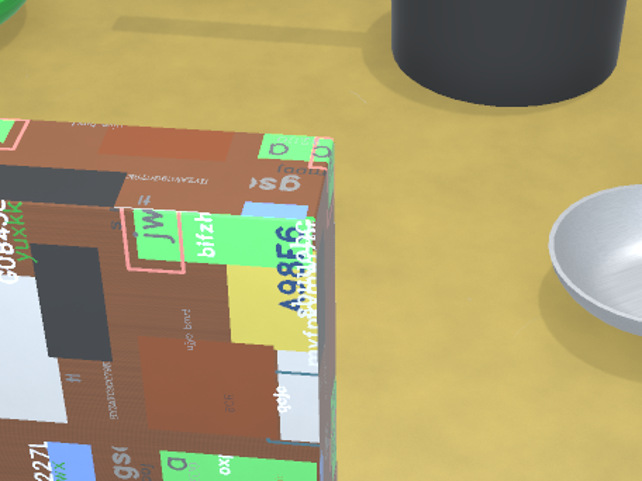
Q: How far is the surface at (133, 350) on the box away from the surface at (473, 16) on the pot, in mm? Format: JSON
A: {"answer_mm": 486}
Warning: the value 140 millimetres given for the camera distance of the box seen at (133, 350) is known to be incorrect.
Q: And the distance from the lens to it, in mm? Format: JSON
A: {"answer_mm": 608}
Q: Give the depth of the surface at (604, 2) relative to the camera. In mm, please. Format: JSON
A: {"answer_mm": 1030}
